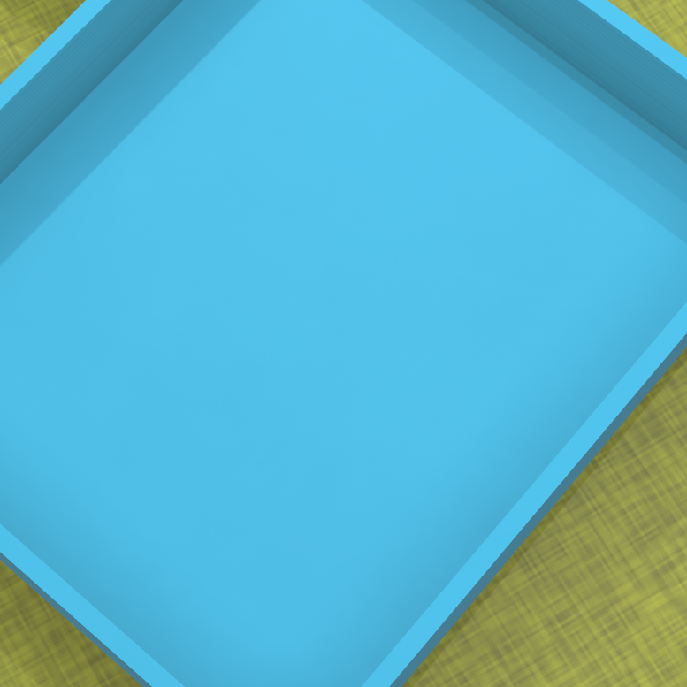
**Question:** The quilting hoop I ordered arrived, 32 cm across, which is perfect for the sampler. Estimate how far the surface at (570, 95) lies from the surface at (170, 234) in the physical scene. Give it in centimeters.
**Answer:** Estimated: 17.5 cm.

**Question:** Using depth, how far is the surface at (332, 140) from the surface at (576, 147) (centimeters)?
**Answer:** Close to 10 cm.

